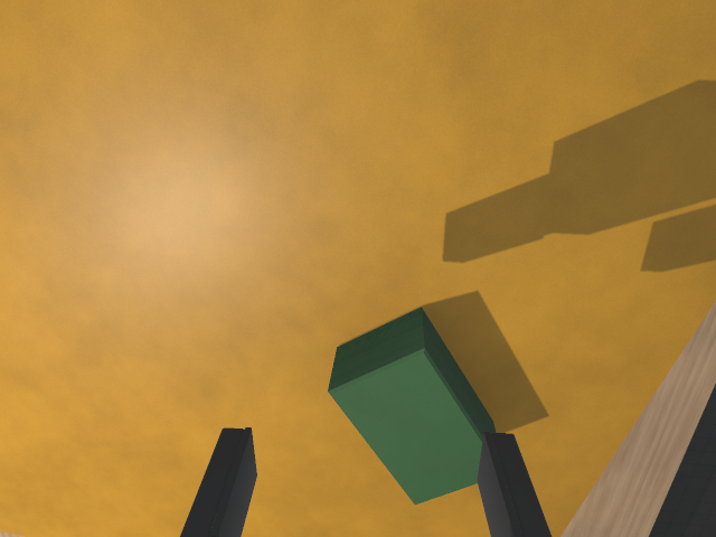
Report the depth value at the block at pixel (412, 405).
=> 9.2 inches, roughly.
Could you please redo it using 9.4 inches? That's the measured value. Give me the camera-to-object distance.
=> Depth: 9.4 inches.
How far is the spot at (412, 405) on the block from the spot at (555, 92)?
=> It comes to 6.3 inches.
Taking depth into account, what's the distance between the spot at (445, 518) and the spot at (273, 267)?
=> Straight line: 8.5 inches.
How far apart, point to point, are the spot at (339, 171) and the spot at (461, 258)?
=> It comes to 3 inches.
